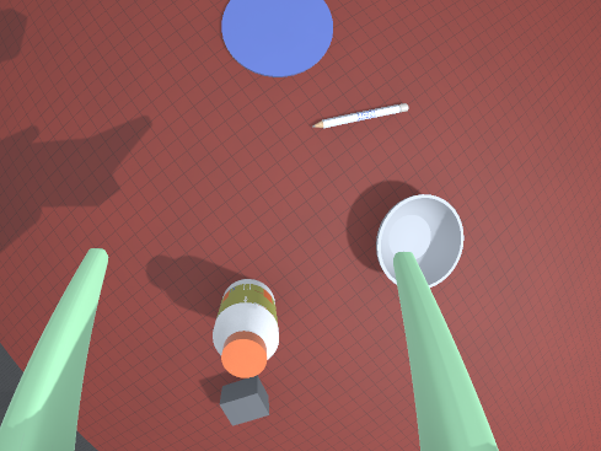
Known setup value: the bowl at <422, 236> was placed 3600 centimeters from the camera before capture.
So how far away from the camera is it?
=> Roughly 33.2 centimeters. The 3600 centimeters figure must have the wrong number or unit.
